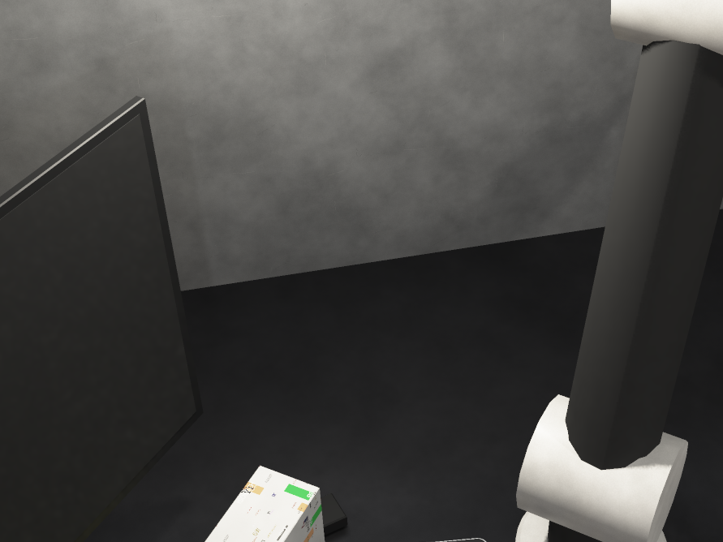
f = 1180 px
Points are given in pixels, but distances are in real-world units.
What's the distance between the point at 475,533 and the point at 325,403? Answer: 225 mm
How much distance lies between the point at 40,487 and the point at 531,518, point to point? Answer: 439 mm
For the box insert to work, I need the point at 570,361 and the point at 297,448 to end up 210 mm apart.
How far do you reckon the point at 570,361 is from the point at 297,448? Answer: 313 mm
